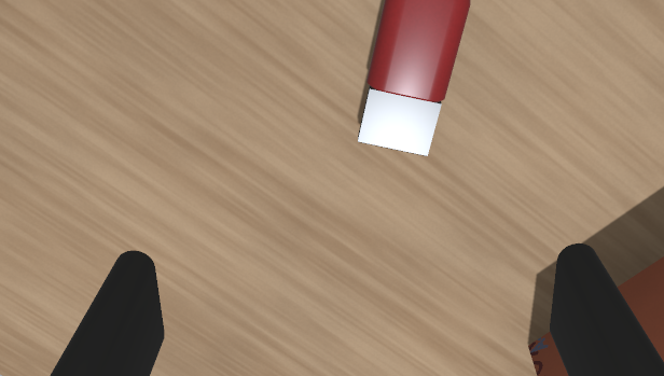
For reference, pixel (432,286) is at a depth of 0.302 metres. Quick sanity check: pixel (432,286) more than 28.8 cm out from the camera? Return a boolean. true
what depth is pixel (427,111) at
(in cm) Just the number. 25.8
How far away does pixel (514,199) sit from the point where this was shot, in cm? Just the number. 28.4
